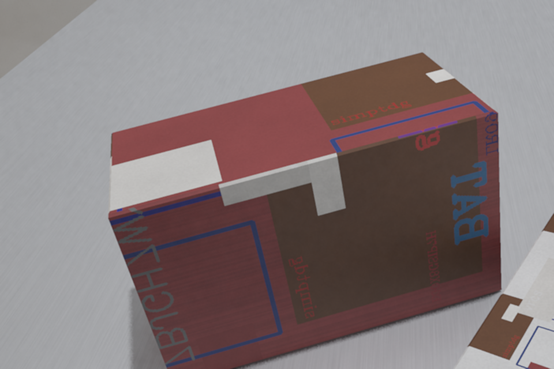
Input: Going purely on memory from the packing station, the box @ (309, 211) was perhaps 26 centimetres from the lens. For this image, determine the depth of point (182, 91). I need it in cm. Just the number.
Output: 48
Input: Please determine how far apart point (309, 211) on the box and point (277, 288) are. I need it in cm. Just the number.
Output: 3
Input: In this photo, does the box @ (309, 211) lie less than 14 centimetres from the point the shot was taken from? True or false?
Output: false
